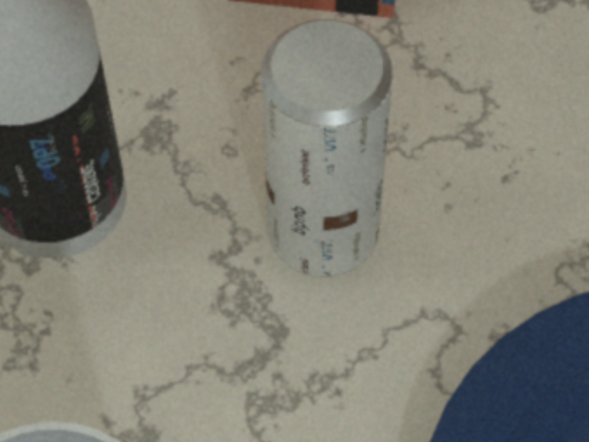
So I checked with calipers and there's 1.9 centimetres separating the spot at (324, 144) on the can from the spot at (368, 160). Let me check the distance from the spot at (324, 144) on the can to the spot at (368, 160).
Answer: 1.9 centimetres
